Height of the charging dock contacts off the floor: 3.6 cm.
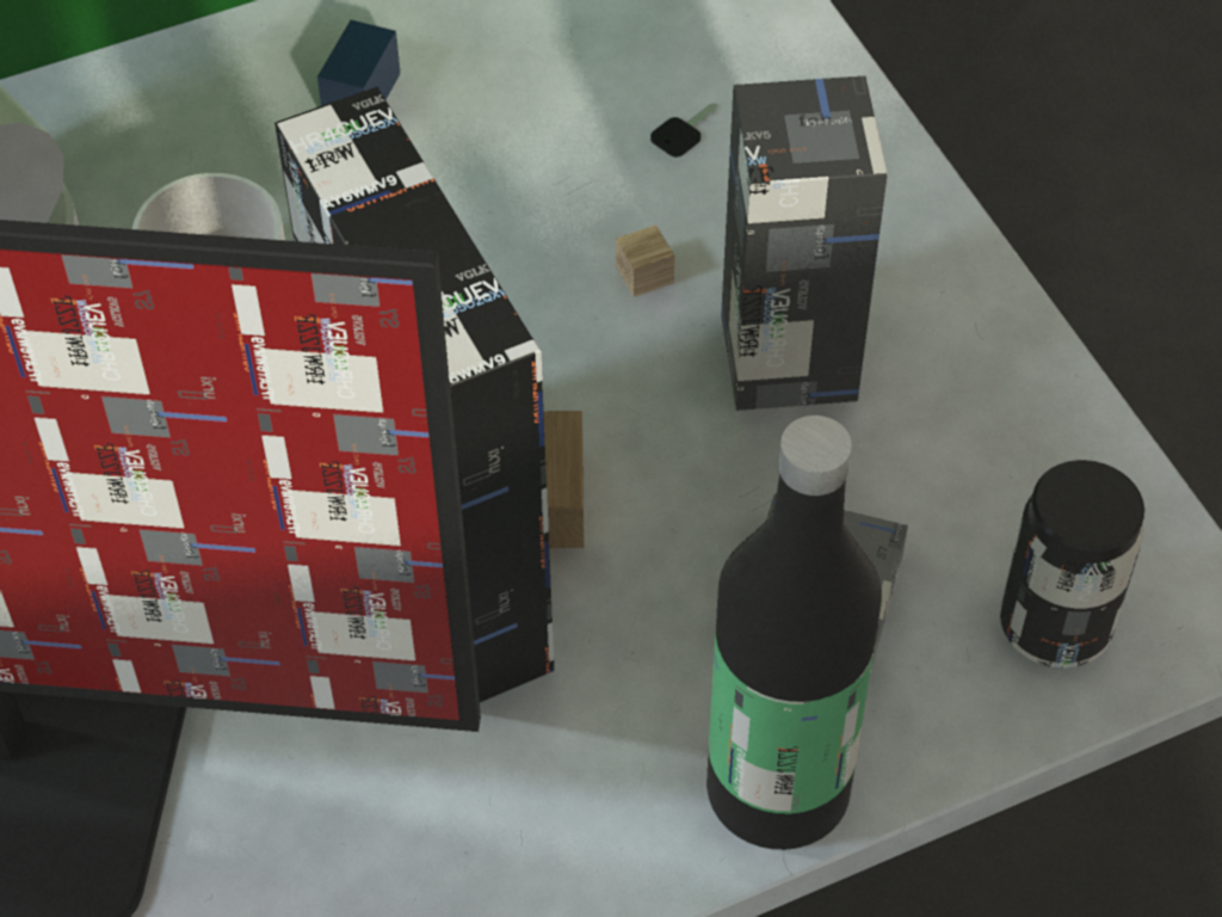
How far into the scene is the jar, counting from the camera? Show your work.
Actual size ≈ 6.1 cm
Edge pixels: (1015, 549), (1130, 578)
Size in the image = √((1130 − 1015)² + (578 − 549)²) = 119 px
Focal length ≈ 2410 px
Depth = focal length × actual size ÷ size in the image = 2410 × 6.1 ÷ 119 = 123.5 cm
